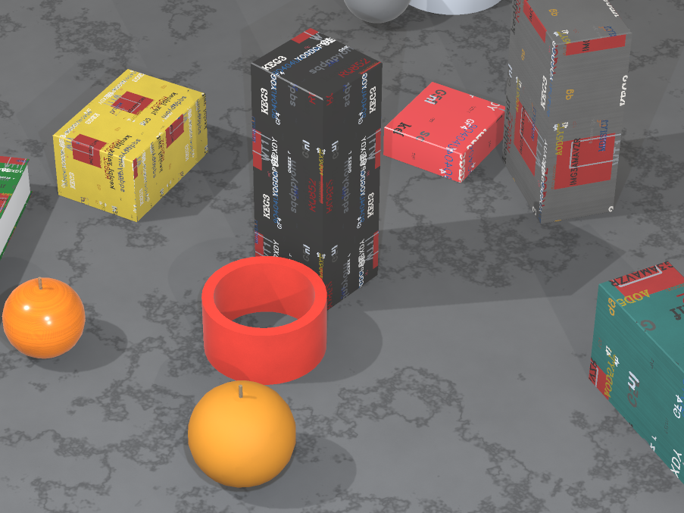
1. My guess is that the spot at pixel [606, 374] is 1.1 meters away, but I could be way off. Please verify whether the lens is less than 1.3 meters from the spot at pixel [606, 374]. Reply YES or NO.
NO
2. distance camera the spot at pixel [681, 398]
approx. 1.4 meters
